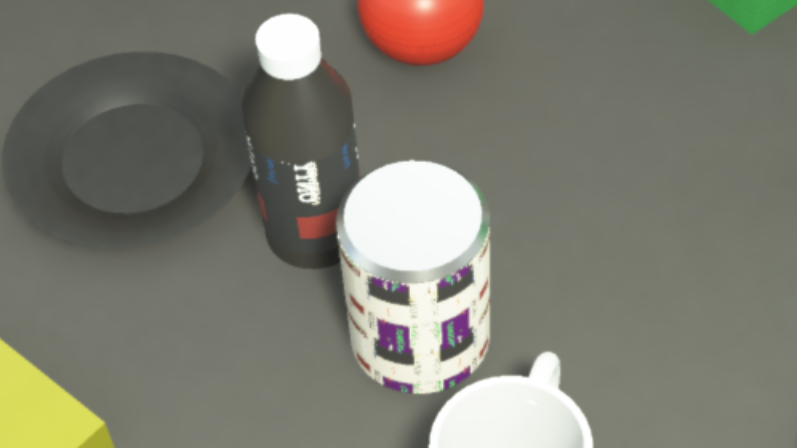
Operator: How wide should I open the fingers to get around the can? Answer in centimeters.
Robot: 7.1 centimetres
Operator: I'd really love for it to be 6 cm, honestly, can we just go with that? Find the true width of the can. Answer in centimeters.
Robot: 7.1 centimetres
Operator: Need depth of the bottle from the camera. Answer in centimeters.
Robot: 82.9 centimetres
